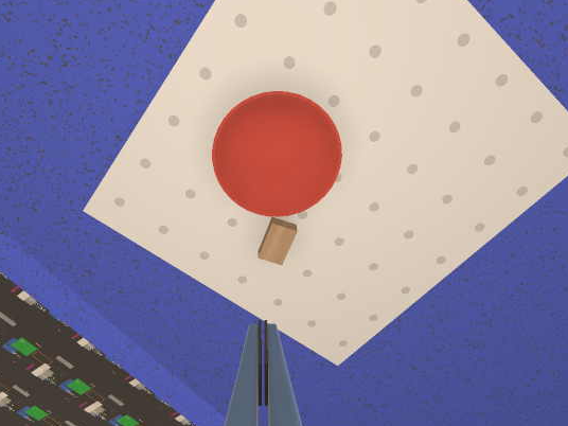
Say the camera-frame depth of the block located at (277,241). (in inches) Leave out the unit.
15.6
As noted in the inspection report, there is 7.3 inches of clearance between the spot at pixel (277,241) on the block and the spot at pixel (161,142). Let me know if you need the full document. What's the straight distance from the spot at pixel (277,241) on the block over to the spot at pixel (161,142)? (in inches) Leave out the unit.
7.3
